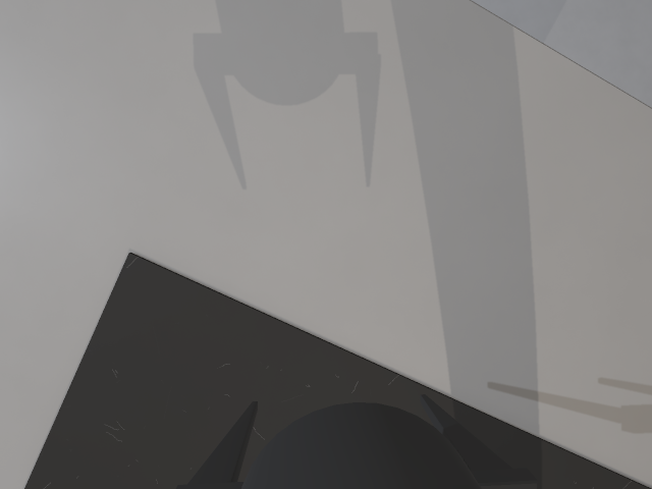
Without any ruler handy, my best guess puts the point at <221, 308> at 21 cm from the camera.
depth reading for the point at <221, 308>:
24.8 cm
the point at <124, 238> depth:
24.4 cm
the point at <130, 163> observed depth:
23.9 cm
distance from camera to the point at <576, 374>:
26.5 cm
